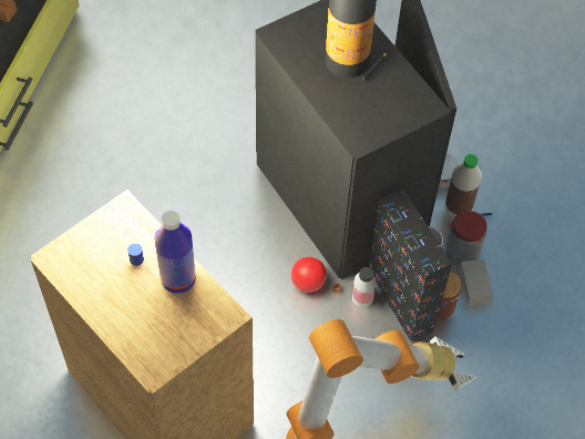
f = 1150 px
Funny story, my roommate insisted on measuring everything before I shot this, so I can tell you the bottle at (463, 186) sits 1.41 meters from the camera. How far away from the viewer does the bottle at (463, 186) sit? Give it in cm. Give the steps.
Distance = 141.0 cm, as given
So the depth is 141.0 cm.
